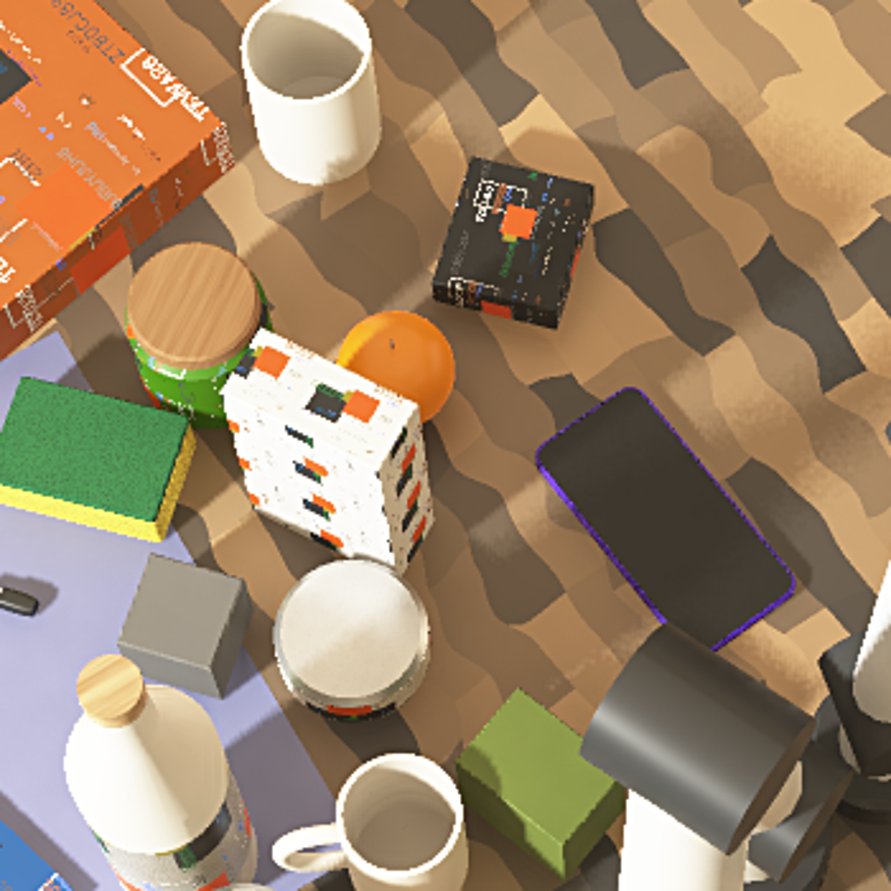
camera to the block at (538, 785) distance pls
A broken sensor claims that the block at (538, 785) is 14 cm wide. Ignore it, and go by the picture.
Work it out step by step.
Physical span ≈ 8.5 cm
Opposite edges: (479, 735), (603, 833)
Span in the image = √((603 - 479)² + (833 - 735)²) = 158 px
Focal length ≈ 3160 px
Depth = focal length · physical span / span in the image = 3160 · 8.5 / 158 = 170.0 cm
